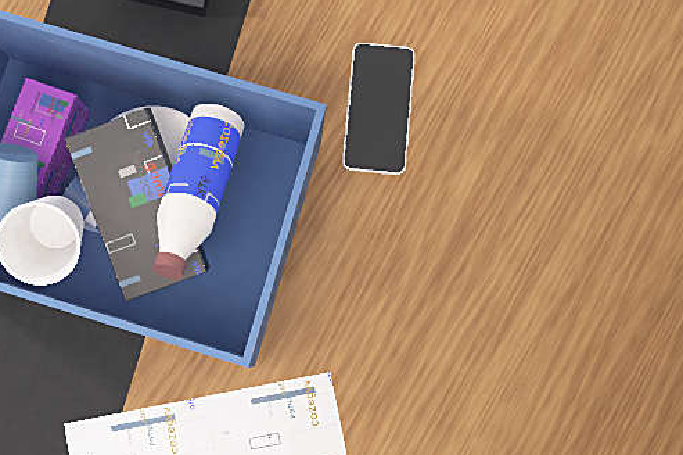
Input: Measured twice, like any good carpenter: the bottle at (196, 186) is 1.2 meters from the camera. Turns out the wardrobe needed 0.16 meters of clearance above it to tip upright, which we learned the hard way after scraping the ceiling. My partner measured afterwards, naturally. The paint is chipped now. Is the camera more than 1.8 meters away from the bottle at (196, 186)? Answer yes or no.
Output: no
